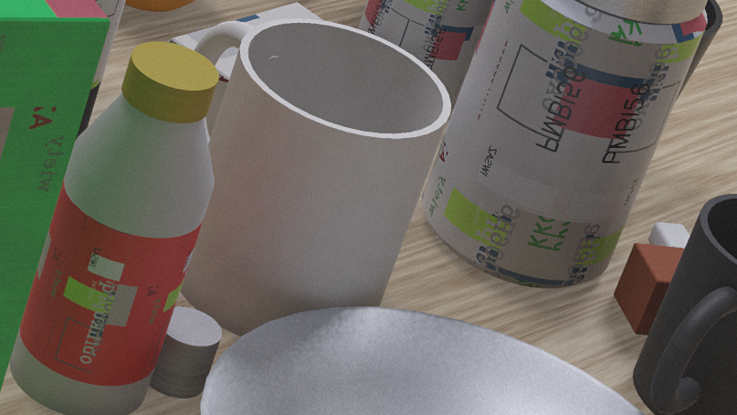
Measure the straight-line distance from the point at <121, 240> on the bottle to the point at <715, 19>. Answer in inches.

14.2

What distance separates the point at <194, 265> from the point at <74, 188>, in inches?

4.7

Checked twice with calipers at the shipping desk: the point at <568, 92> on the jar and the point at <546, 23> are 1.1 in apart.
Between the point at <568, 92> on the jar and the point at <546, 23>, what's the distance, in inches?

1.1

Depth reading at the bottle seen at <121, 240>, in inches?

39.1

